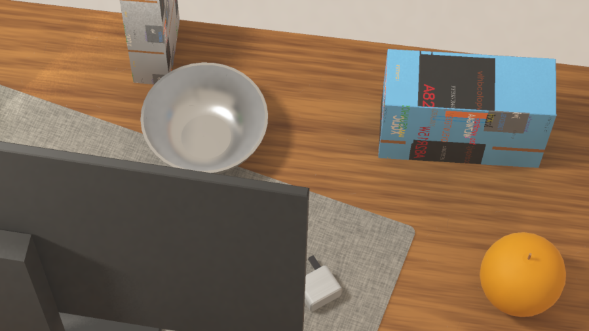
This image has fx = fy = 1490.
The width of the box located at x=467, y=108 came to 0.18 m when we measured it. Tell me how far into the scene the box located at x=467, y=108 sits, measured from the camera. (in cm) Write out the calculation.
True size ≈ 18.0 cm (as stated)
Edges: (380, 103), (555, 113)
Size in the image = √((555 - 380)² + (113 - 103)²) = 175 px
Depth = focal length × true size / size in the image = 1490 × 18.0 / 175 = 153.3 cm
